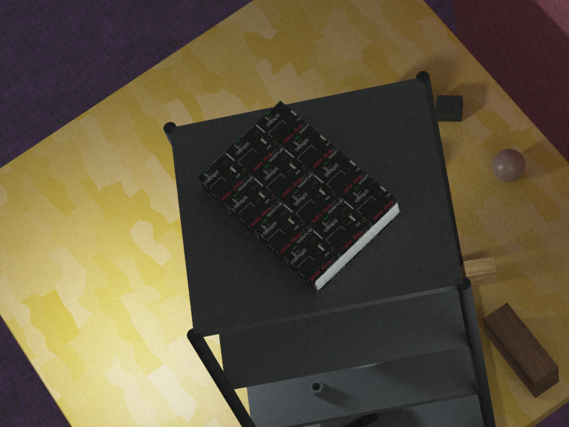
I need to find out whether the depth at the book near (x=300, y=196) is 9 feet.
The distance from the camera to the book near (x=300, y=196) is 7 feet.
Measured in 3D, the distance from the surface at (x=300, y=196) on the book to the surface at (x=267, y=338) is 0.9 feet.
